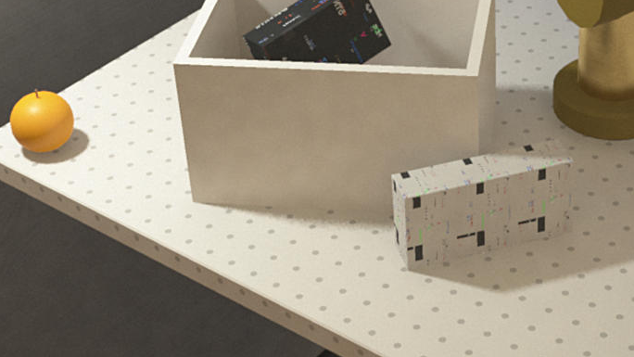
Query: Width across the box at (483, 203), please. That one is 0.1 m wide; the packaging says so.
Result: 0.1 m
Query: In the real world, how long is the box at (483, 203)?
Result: approx. 0.19 m
